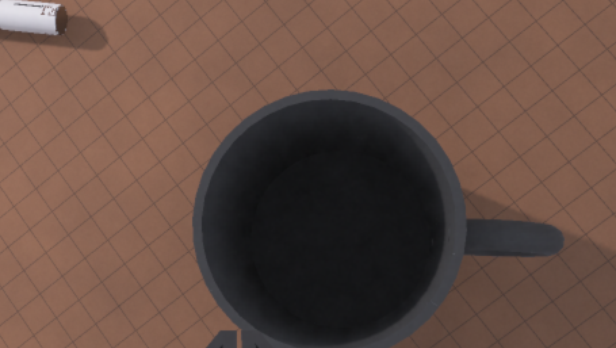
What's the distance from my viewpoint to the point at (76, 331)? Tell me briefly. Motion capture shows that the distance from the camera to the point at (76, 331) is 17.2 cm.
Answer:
From what you told me, 17.2 cm.
